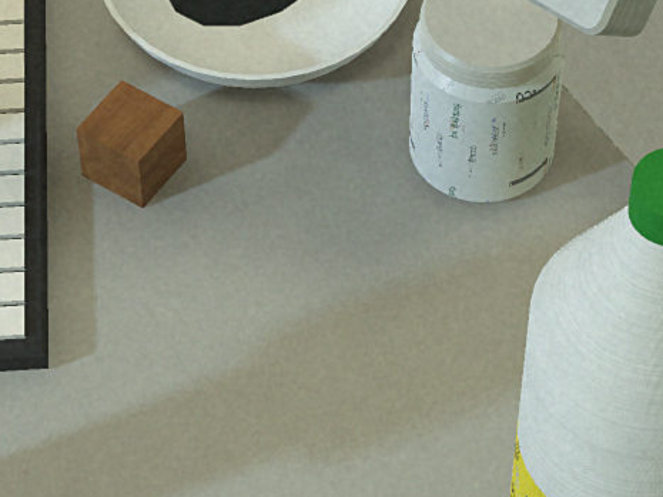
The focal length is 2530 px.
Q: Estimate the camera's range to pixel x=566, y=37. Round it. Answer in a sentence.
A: The distance from the camera to pixel x=566, y=37 is 2.35 m.
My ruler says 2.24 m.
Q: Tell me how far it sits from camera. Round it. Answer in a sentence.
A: Relative to the camera, pixel x=566, y=37 sits at a depth of 2.24 m.
